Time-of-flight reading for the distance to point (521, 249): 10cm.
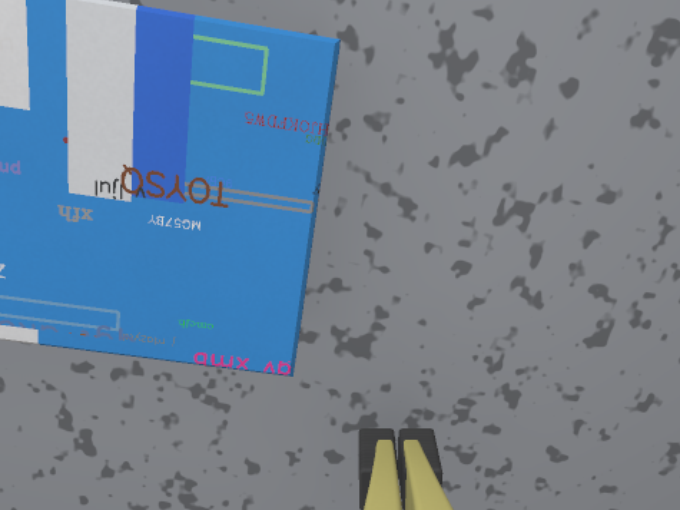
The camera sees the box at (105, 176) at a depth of 7.6cm.
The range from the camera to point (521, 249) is 10cm.
